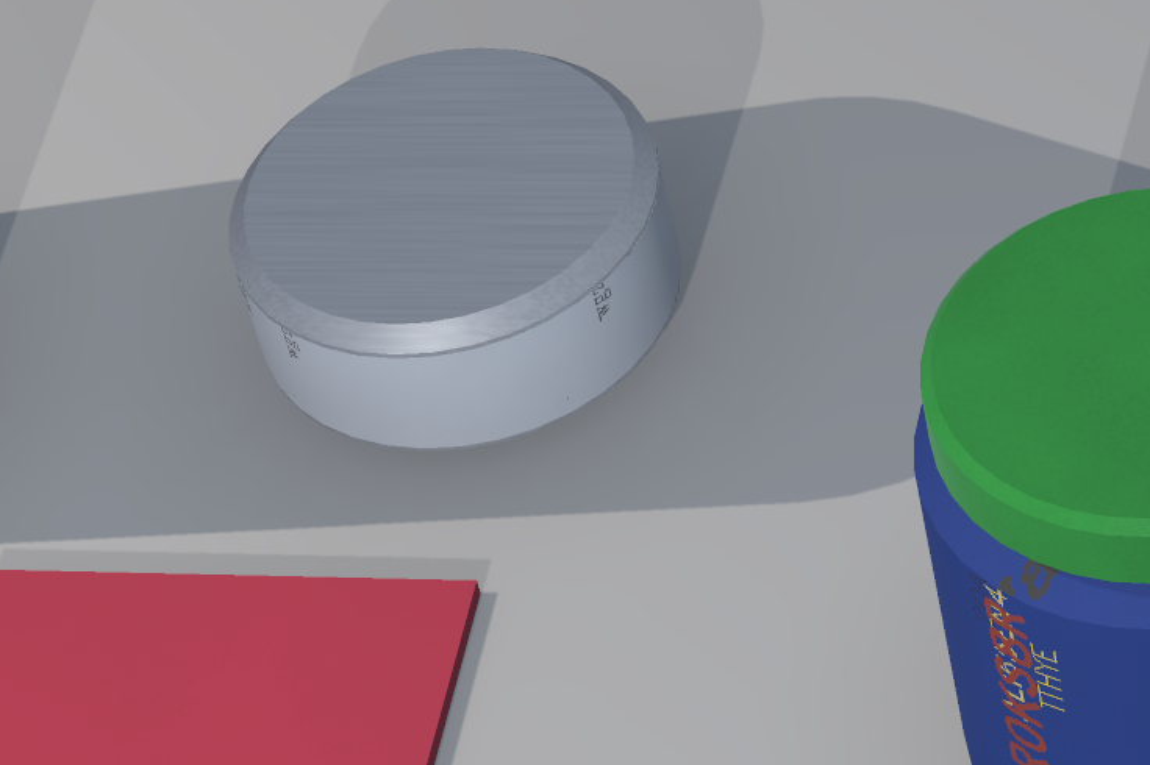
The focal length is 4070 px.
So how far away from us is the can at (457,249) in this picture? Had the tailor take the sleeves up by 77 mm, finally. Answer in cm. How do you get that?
Physical span ≈ 8.3 cm
Edge pixels: (250, 313), (664, 184)
Span in the image = √((664 − 250)² + (313 − 184)²) = 434 px
Depth = focal length × physical span / span in the image = 4070 × 8.3 / 434 = 77.8 cm
